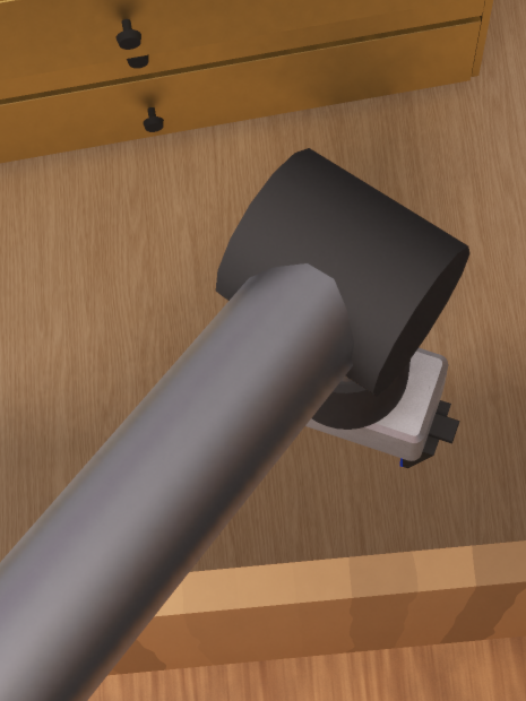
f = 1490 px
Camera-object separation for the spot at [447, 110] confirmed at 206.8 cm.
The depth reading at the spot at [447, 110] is 206.8 cm.
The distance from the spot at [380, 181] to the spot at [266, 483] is 44.8 cm.
